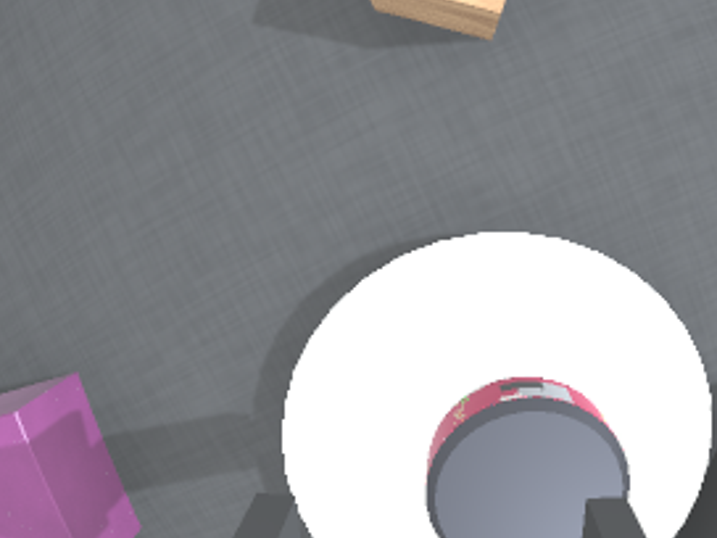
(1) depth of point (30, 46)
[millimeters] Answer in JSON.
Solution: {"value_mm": 288}
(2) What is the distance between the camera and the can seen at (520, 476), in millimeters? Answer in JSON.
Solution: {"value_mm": 247}
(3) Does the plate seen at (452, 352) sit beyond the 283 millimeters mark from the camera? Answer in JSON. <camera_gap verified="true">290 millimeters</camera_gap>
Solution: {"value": true}
